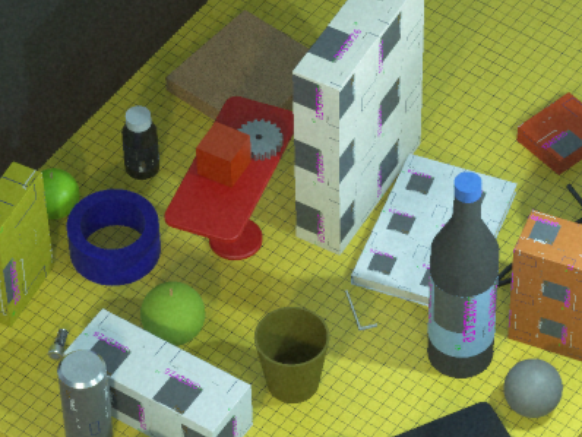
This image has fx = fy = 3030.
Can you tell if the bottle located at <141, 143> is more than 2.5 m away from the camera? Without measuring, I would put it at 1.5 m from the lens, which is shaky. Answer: yes
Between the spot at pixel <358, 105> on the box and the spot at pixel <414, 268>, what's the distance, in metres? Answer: 0.2 m
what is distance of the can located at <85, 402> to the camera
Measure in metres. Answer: 3.3 m
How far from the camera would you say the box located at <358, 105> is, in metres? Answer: 3.4 m
